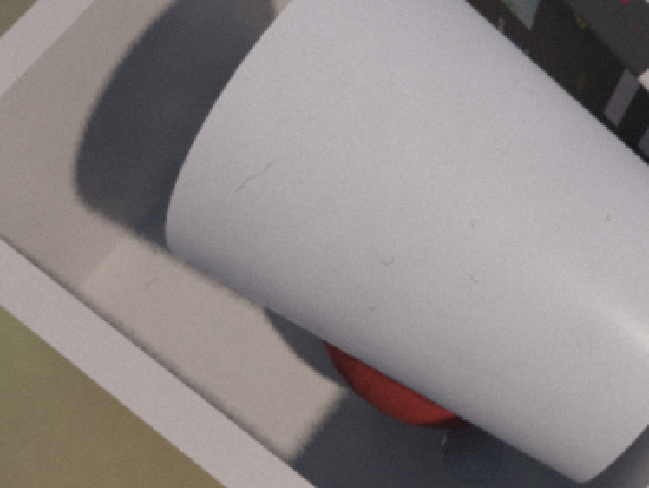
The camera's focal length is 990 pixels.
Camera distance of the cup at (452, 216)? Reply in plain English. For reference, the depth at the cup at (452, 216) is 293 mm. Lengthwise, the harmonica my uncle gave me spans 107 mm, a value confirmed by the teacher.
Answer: It's 293 mm.
